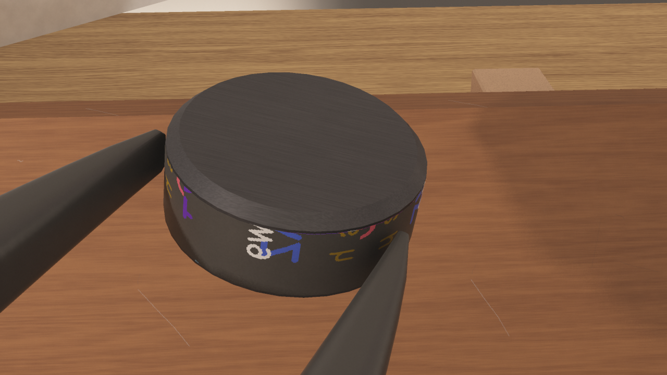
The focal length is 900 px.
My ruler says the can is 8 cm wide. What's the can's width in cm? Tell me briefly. According to the information above, 8 cm.
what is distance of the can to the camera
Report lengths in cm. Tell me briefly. 26.7 cm.
